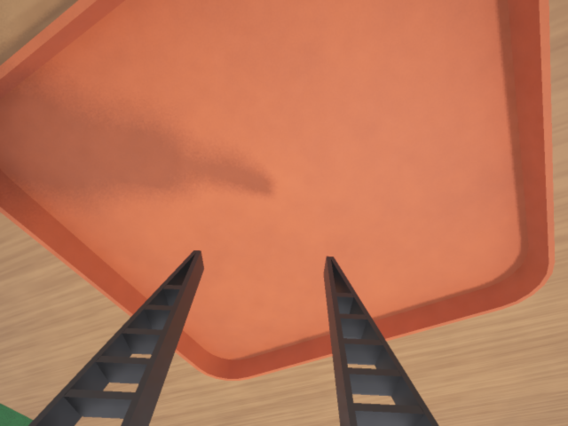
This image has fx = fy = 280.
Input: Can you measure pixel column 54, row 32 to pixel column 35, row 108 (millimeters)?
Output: 59 mm
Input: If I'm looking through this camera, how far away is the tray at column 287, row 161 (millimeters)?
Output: 178 mm
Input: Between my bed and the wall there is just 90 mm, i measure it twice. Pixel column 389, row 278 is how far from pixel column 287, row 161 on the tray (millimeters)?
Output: 131 mm
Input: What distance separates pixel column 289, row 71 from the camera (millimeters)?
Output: 151 mm
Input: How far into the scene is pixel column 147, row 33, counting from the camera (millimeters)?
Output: 142 mm
